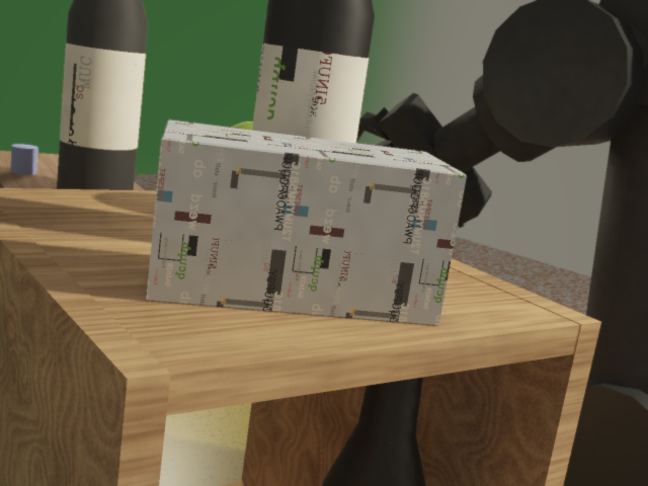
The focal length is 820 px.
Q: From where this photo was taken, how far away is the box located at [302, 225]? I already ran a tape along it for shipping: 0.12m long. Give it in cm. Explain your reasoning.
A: Real size = 12.0 cm, as given
Opposite edges: (155, 210), (453, 247)
Size in pixels = sqrt((453 - 155)**2 + (247 - 210)**2) = 300 px
Depth = focal length * real size / size in pixels = 820 * 12.0 / 300 = 32.8 cm
